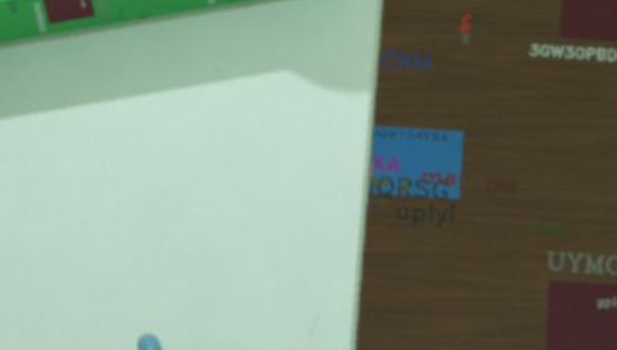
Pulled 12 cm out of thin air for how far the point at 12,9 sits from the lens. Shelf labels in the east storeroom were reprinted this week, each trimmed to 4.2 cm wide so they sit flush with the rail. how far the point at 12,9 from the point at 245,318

18.1 cm

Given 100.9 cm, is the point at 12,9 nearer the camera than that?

no

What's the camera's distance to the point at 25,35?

124.8 cm

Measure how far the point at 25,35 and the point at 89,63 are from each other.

3.3 cm

